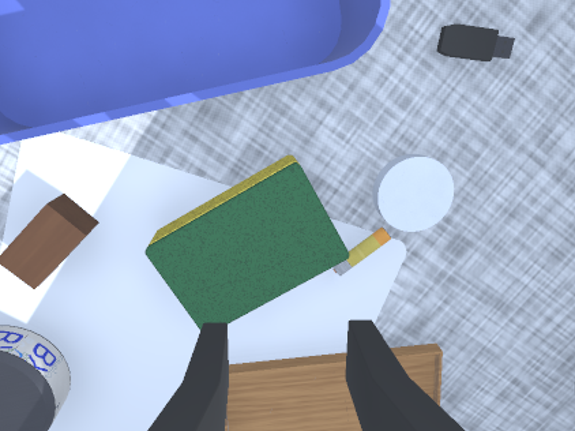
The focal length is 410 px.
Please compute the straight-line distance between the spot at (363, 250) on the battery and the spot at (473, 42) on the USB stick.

Roughly 5.8in

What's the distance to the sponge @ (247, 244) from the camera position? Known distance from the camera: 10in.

10in

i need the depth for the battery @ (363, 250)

Roughly 11.5in

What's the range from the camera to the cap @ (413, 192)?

Roughly 11.1in

